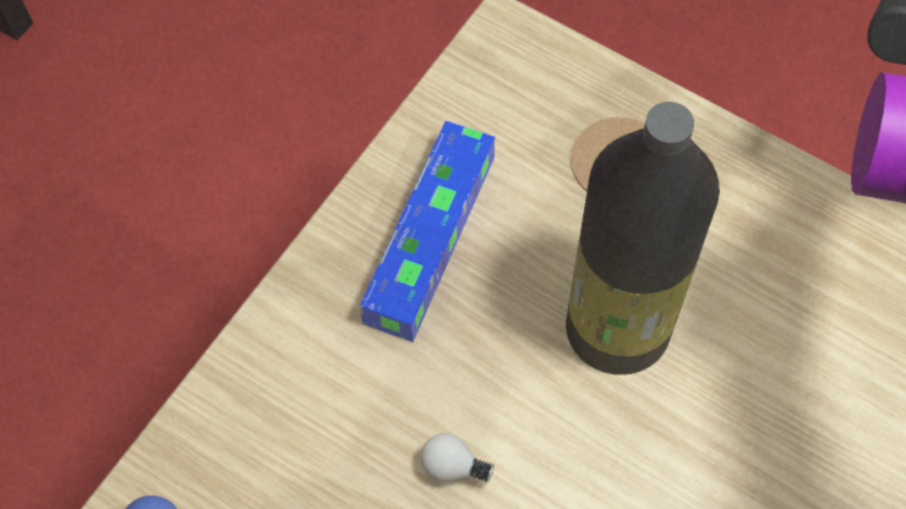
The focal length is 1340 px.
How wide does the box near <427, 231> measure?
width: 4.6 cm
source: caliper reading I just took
4.6 cm wide.
